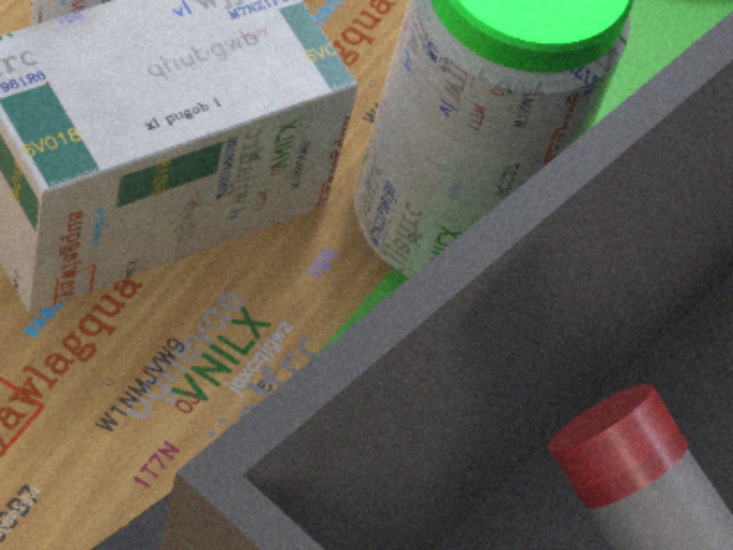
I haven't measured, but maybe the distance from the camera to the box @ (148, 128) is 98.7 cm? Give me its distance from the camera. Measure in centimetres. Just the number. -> 82.2
